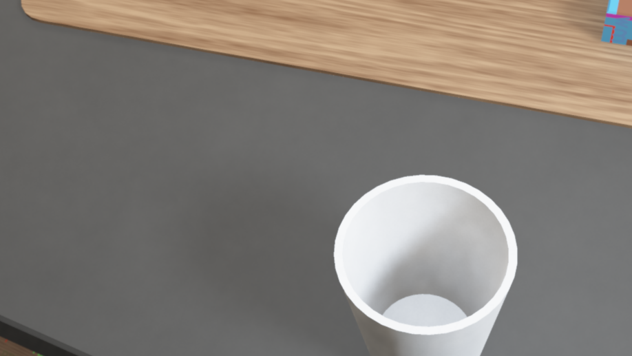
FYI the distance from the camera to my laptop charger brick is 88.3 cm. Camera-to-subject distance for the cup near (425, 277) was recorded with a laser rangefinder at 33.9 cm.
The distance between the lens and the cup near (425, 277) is 33.9 cm.
